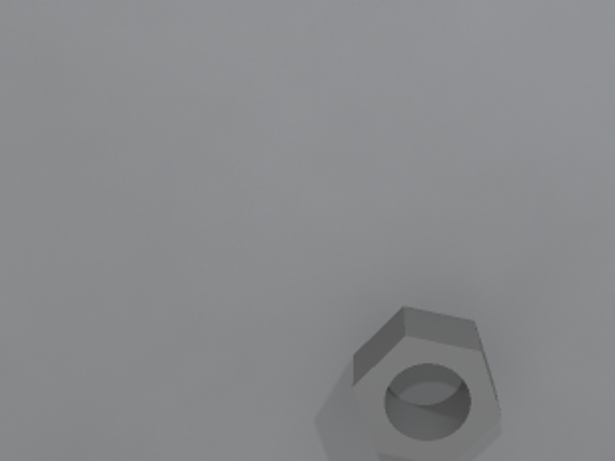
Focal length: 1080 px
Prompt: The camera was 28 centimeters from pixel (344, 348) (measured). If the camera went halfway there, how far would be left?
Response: 14 centimeters

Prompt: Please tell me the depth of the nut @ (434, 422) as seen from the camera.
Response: 28 centimeters

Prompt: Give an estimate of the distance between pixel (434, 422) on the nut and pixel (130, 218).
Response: 9 centimeters

